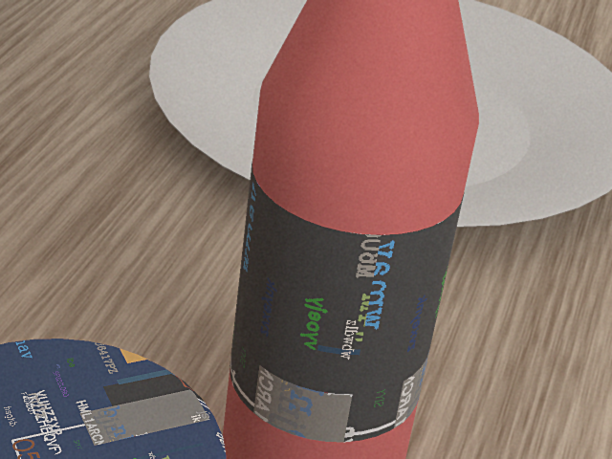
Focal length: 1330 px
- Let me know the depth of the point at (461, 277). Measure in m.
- Approx. 0.536 m.
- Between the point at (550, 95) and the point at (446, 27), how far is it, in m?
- Approx. 0.332 m.
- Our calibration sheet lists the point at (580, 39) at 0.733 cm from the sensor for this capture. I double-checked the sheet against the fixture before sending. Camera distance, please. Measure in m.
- About 0.733 m, going by the photo. Is 0.733 cm a typo?
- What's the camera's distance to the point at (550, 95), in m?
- Approx. 0.654 m.
